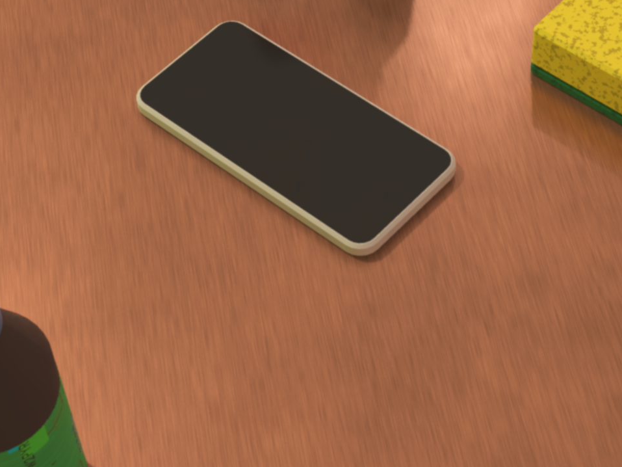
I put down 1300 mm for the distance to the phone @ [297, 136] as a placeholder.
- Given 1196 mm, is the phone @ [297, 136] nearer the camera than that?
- Yes
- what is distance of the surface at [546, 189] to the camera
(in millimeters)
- Around 772 mm
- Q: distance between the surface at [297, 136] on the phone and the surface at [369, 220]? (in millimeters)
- Around 61 mm
